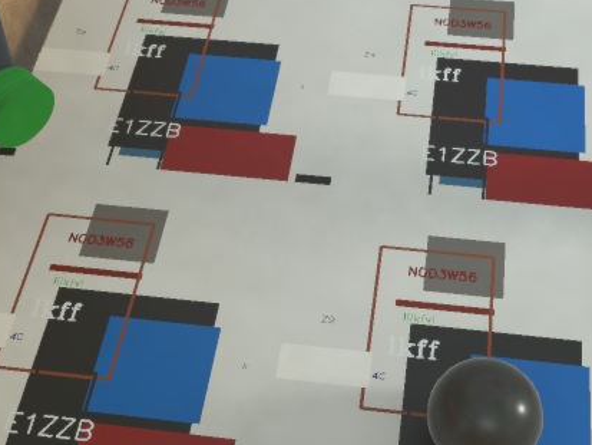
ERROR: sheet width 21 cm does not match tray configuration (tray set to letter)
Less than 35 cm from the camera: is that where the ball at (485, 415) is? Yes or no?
no
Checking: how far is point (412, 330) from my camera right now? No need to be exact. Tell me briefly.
Depth: 58 cm.
